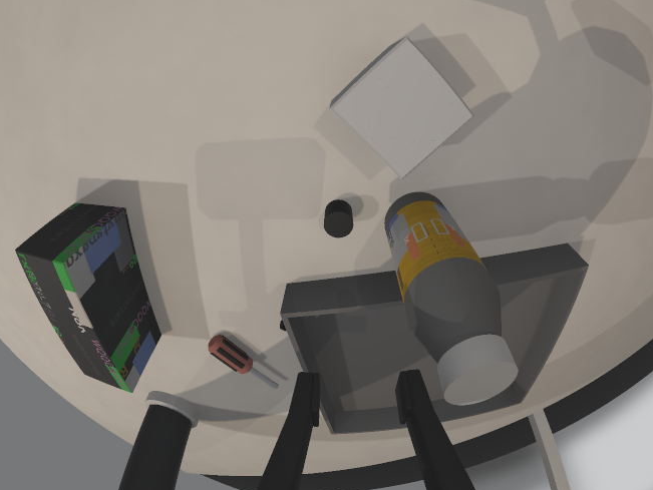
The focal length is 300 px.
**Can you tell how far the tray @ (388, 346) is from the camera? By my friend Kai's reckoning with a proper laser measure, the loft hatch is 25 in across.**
11 in

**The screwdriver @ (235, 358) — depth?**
11 in

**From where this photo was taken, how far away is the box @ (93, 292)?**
7 in

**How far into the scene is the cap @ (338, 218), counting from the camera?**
7 in

